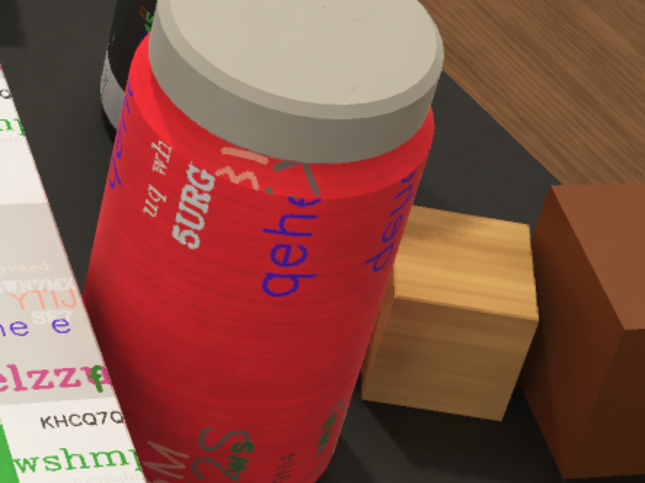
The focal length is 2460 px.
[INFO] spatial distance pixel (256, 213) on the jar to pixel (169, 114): 0.026 m.
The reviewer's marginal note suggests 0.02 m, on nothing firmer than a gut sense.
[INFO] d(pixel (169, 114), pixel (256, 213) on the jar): 0.026 m.
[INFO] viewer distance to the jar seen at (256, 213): 0.481 m.
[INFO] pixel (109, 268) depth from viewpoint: 0.513 m.
